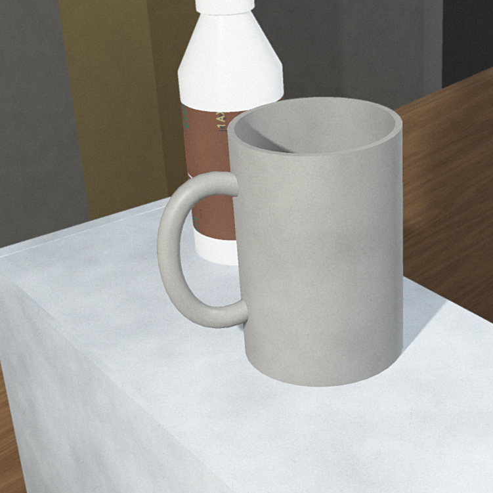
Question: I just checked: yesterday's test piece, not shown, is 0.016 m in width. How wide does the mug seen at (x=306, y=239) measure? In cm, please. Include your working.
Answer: Distance from the camera ≈ 46.6 cm
Endpoints: (157, 241), (402, 241)
Apparent size = 402 − 157 = 245 px
Focal length ≈ 1070 px
True size = distance from the camera × apparent size / focal length = 46.6 × 245 / 1070 = 10.7 cm
